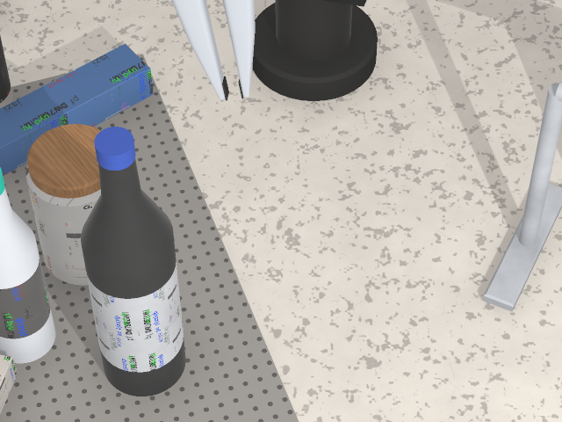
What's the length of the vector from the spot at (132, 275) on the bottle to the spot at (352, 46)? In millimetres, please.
483
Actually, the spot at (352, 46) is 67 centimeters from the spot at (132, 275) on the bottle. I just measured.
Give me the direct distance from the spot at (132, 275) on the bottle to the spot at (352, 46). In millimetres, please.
670
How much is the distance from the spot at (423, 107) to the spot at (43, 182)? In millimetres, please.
625
